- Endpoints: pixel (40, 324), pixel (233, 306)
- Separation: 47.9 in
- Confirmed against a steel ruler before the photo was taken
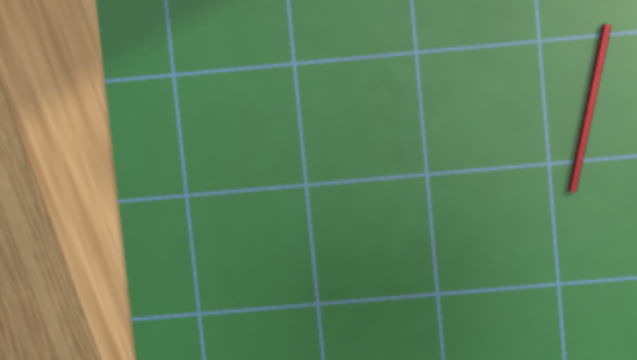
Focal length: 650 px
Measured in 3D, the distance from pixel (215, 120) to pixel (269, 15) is 2.7 in.
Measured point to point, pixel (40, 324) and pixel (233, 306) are 47.9 in apart.
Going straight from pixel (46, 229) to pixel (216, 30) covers 46.9 in.
